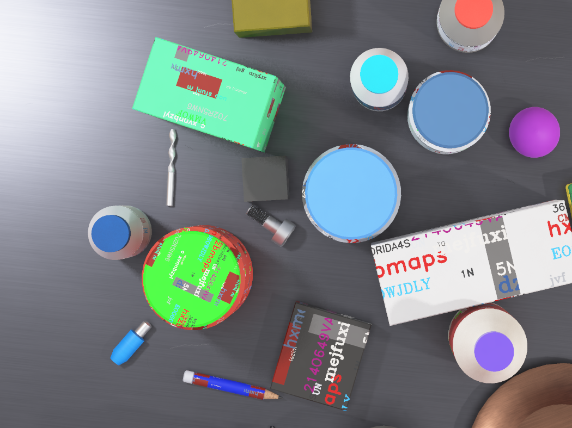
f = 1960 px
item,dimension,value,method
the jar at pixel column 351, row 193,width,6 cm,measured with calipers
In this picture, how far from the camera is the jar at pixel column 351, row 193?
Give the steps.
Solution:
Physical size = 6.0 cm (given)
Edge pixels: (302, 193), (400, 193)
Size in pixels = 400 - 302 = 98 px
Depth = focal length * physical size / size in pixels = 1960 * 6.0 / 98 = 120.0 cm
